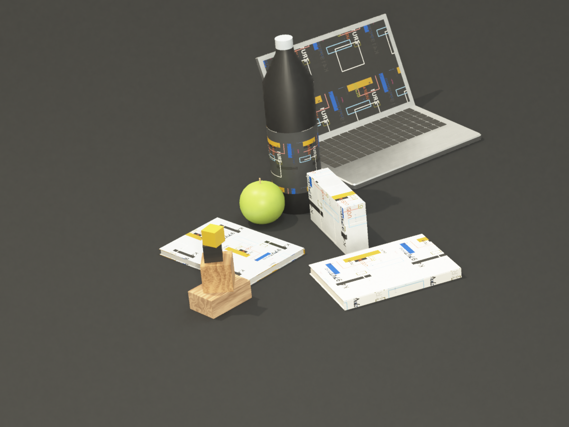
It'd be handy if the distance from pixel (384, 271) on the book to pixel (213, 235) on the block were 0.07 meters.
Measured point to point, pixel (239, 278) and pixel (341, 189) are 0.26 meters apart.
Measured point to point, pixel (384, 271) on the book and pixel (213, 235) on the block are 0.29 meters apart.
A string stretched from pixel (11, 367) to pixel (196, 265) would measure 0.39 meters.
